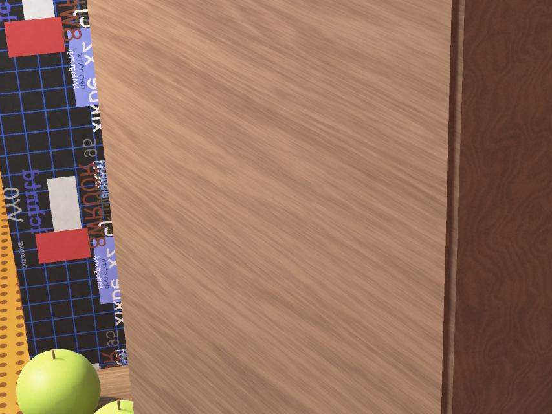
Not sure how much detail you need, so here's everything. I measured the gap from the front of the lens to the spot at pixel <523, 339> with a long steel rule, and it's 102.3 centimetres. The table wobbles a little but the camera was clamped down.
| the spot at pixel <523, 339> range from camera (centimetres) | 102.3 |
